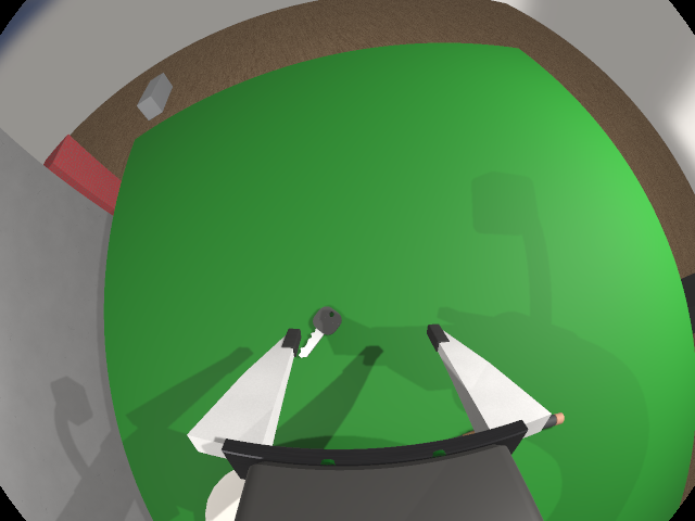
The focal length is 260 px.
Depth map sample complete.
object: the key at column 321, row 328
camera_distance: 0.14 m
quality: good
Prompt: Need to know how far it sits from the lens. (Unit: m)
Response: 0.14 m

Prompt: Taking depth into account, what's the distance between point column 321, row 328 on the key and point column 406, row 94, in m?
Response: around 0.215 m

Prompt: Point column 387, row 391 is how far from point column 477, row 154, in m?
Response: around 0.181 m

